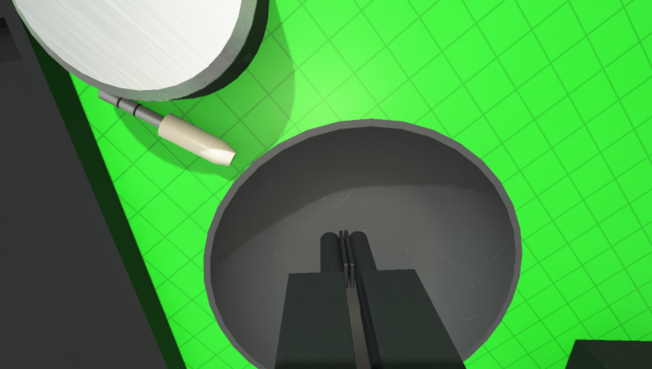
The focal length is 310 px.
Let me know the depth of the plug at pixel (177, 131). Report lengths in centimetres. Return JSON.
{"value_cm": 13.9}

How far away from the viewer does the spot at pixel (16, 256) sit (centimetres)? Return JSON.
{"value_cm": 16.4}

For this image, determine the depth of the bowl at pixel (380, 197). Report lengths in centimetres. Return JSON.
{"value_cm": 15.9}

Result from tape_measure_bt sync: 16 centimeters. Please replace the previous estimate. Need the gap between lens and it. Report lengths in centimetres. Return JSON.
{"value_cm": 16}

